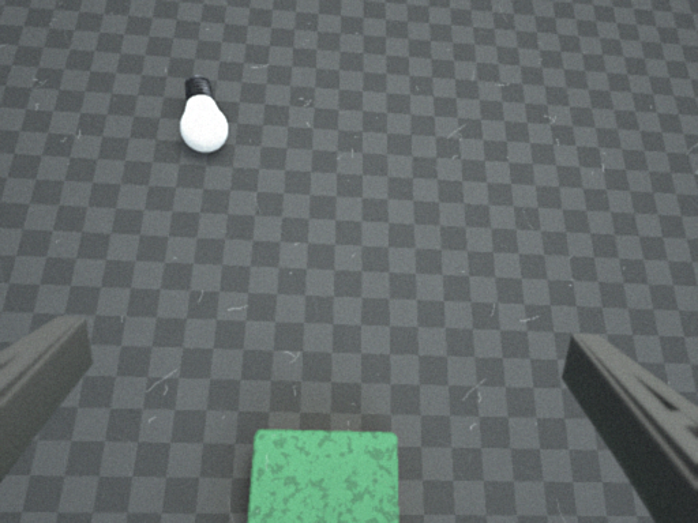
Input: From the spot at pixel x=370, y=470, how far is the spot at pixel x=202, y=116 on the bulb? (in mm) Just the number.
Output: 222
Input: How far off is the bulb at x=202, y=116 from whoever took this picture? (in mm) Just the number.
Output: 314
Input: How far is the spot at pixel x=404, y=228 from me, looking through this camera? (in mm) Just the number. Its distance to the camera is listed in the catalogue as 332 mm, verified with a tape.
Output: 332
